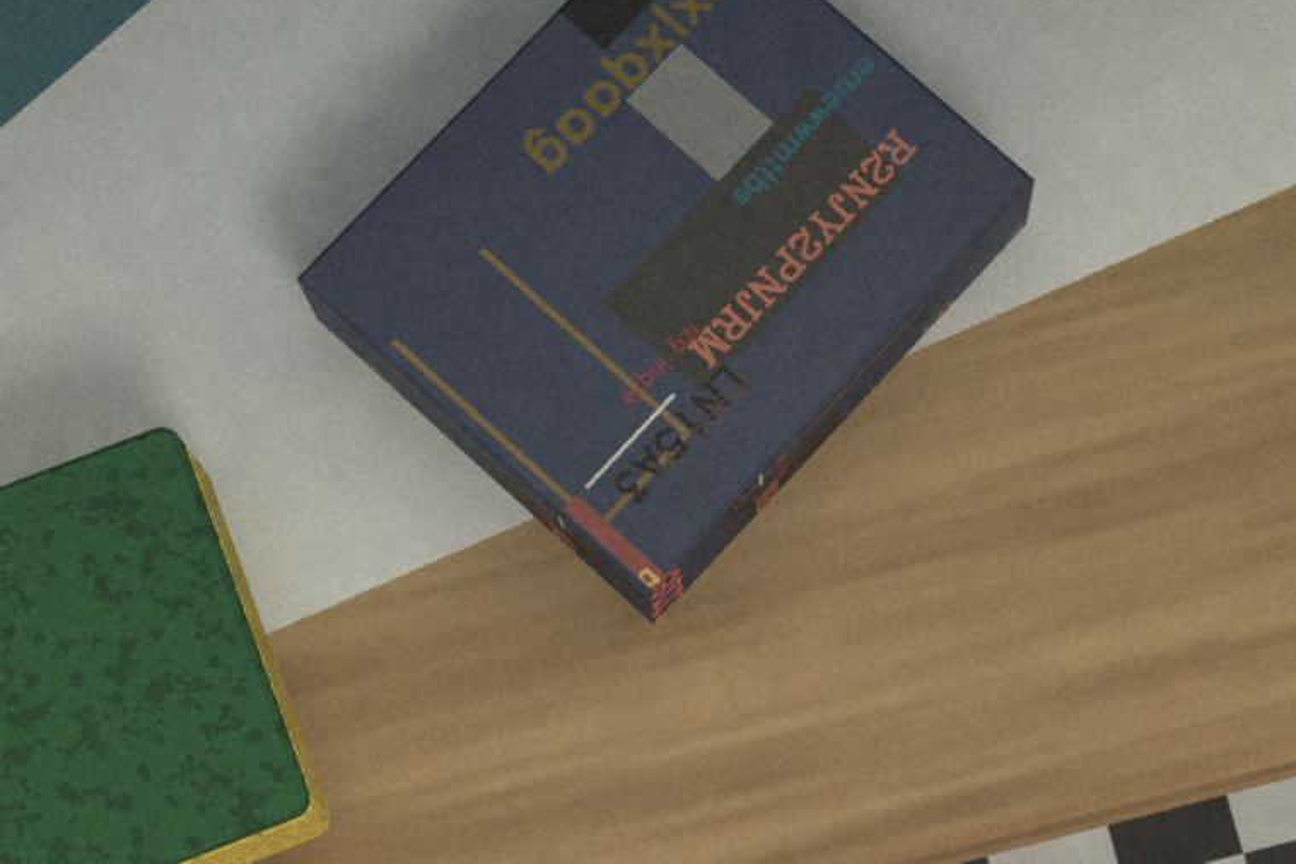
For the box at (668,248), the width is 9 centimetres.
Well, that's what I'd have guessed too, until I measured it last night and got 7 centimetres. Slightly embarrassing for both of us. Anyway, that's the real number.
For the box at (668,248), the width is 7 centimetres.
